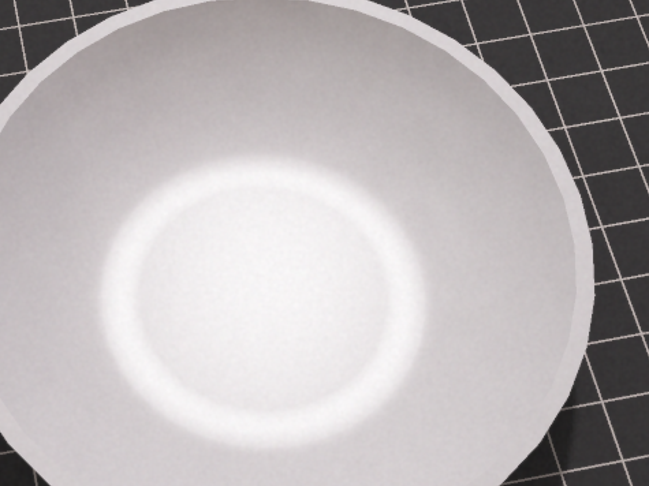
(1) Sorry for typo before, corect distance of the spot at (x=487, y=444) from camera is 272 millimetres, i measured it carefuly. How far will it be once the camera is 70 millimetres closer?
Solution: 202 millimetres
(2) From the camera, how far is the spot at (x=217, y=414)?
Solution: 285 millimetres
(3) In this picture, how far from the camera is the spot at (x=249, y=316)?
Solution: 294 millimetres
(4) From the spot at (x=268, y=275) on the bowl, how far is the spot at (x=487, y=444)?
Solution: 52 millimetres
